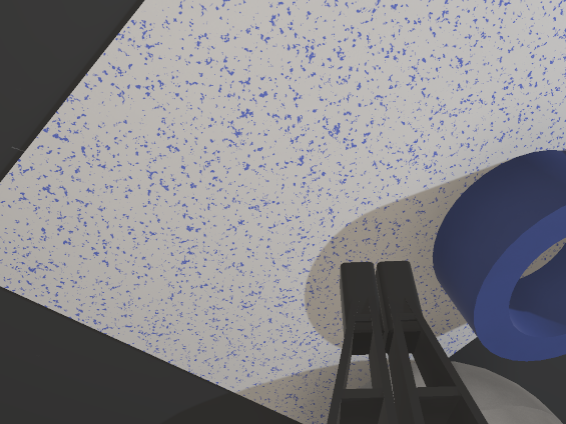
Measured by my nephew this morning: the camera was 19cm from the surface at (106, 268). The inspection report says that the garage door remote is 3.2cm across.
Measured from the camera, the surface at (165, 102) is 15.6cm away.
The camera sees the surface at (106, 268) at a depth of 19cm.
